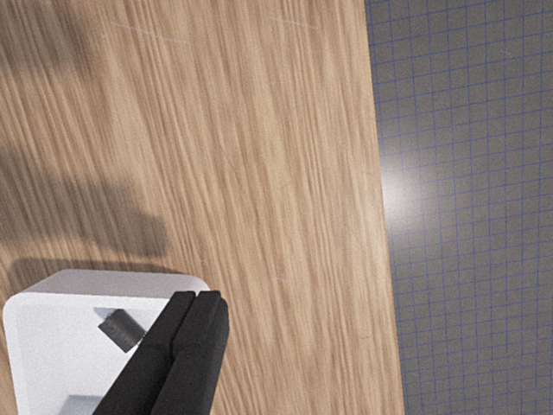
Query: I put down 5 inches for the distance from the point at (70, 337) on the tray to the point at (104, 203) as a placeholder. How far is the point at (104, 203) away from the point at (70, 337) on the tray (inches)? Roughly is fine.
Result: 4 inches.
